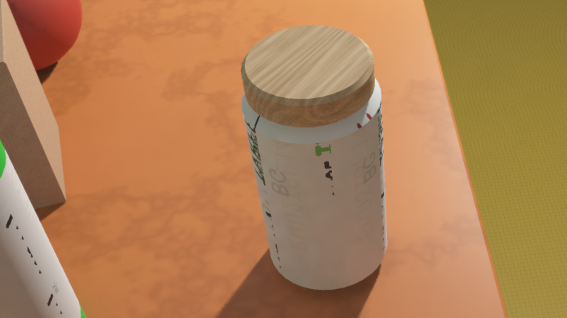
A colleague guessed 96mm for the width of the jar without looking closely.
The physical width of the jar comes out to 58mm.
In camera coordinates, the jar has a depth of 339mm.
